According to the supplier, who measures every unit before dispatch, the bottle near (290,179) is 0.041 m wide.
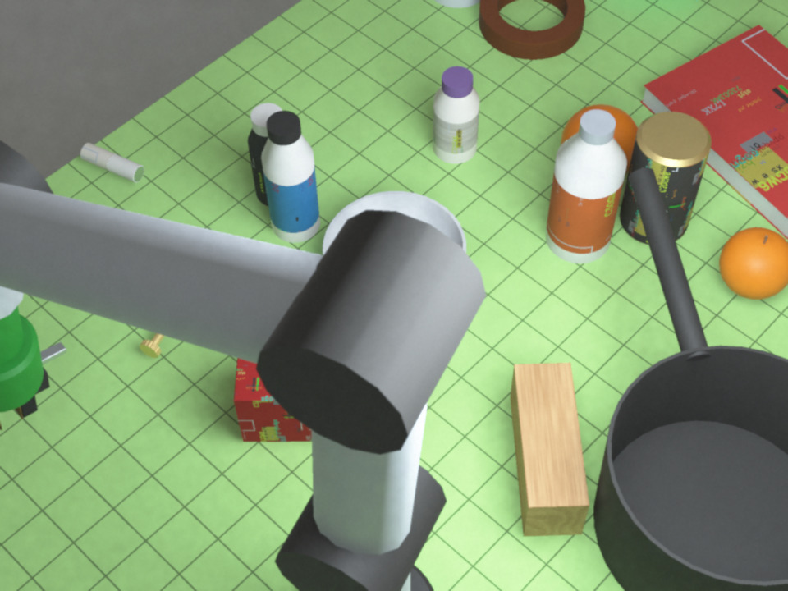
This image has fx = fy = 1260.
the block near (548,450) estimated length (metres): 0.128
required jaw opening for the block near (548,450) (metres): 0.049
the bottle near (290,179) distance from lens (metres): 1.02
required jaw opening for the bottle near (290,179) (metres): 0.041
